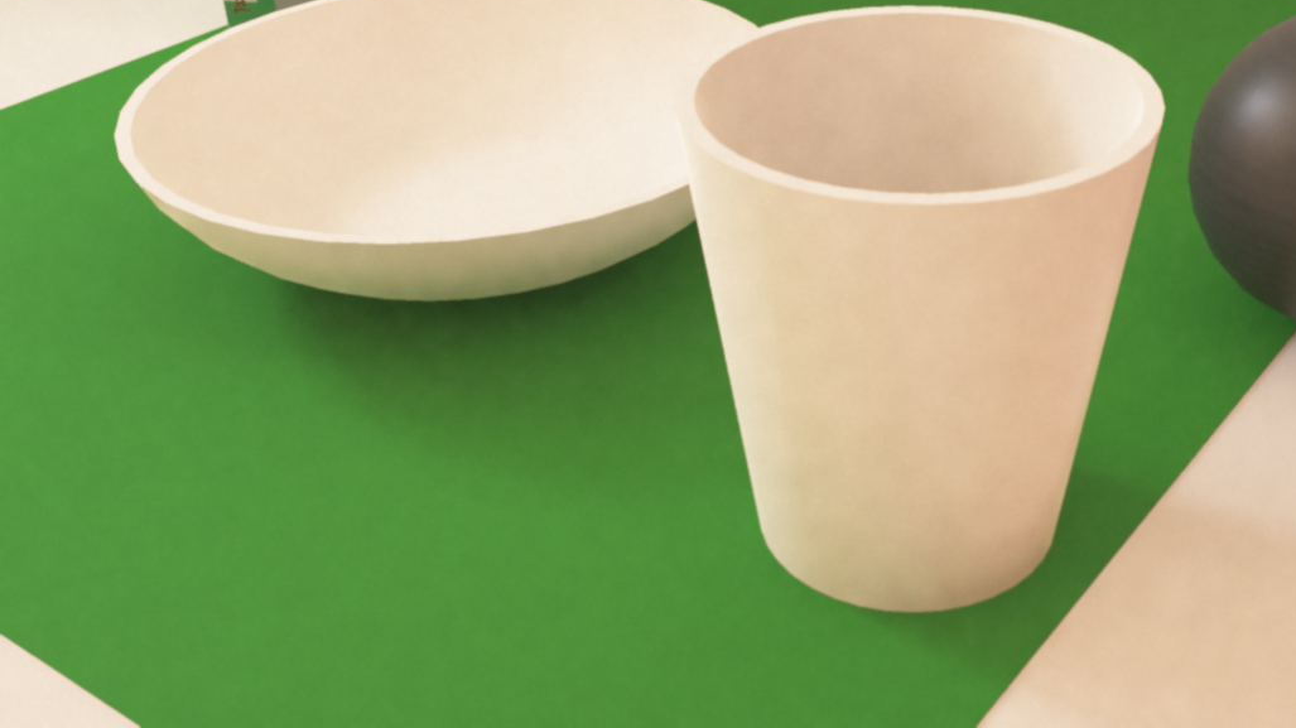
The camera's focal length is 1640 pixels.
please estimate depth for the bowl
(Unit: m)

The depth is 0.422 m.

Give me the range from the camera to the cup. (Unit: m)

0.23 m.

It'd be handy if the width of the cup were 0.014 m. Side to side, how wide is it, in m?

Around 0.064 m, I'd say.

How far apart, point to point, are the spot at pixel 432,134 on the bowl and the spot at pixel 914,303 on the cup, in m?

It's about 0.226 m.

